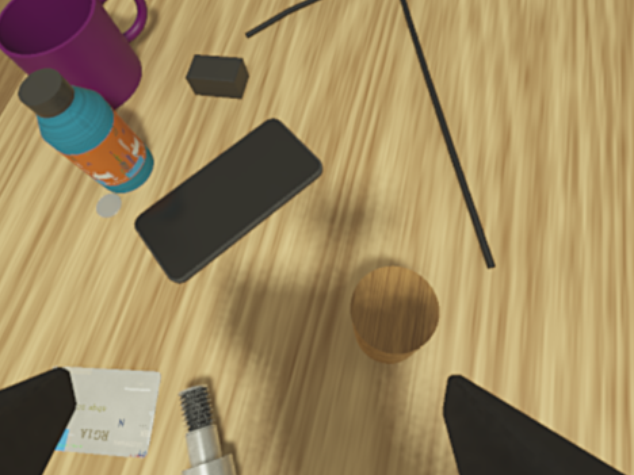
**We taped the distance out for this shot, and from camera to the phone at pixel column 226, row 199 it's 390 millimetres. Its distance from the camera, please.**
The camera sees the phone at pixel column 226, row 199 at a depth of 390 millimetres.

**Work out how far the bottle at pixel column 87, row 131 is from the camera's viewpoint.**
The camera is separated from the bottle at pixel column 87, row 131 by 336 millimetres.

